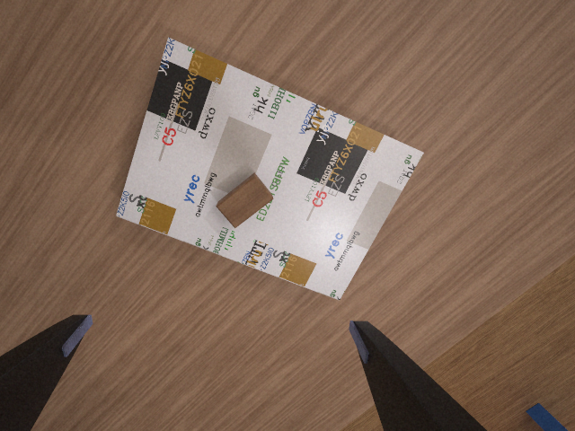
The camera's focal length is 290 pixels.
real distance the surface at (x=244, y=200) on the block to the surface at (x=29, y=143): 18 centimetres
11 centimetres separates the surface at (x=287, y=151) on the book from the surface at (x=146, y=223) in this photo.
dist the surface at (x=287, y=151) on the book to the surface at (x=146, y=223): 11 centimetres
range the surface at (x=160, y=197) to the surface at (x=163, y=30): 11 centimetres
